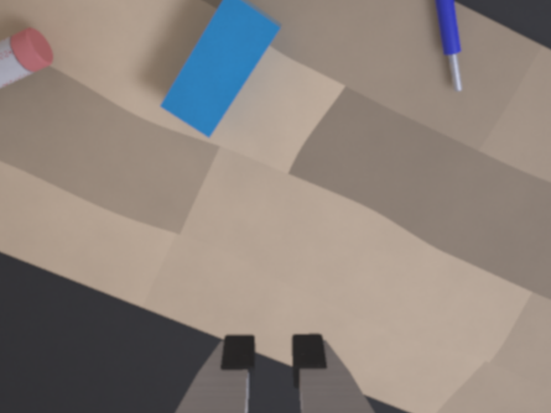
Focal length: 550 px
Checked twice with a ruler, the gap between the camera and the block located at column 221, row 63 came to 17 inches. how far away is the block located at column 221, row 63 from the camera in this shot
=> Relative to the camera, the block located at column 221, row 63 sits at a depth of 17 inches.
